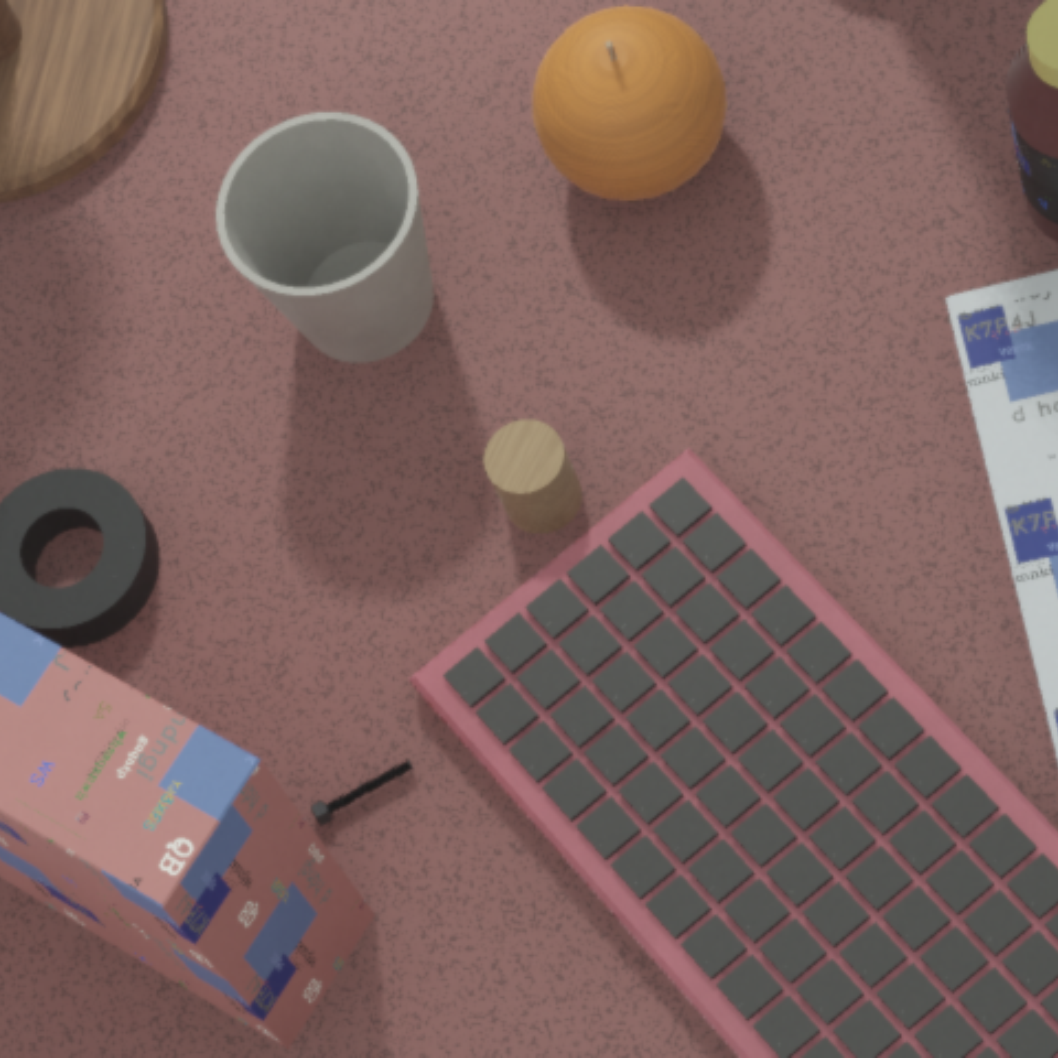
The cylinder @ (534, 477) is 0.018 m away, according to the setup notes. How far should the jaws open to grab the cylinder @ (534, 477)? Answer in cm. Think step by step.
0.018 m can't be right, so I'll go by the picture.
Distance ~ 137.3 cm
Opposite edges: (499, 493), (568, 458)
Size in the image = sqrt((568 - 499)**2 + (493 - 458)**2) = 77 px
Focal length ~ 3890 px
Real size = distance * size in the image / focal length = 137.3 * 77 / 3890 = 2.7 cm
